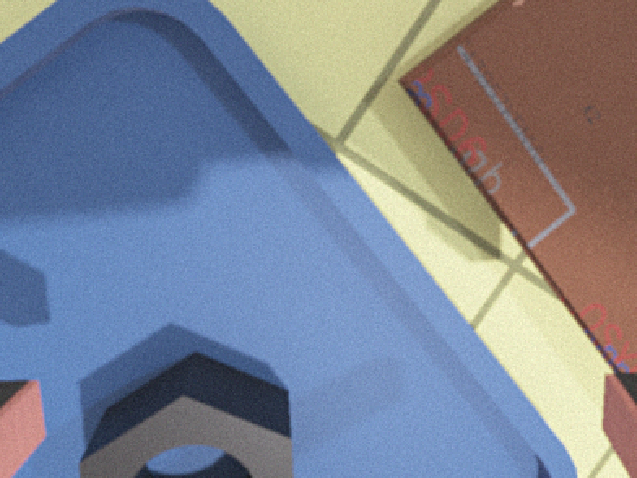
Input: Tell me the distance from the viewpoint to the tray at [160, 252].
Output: I'd say 14 cm.
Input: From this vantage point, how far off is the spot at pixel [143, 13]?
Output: About 12.8 cm.
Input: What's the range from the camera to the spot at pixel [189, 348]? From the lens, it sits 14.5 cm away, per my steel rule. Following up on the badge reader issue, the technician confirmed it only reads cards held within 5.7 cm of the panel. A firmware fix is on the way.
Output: It's 14.5 cm, as stated.
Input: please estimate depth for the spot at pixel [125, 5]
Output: The camera is 12 cm from the spot at pixel [125, 5].
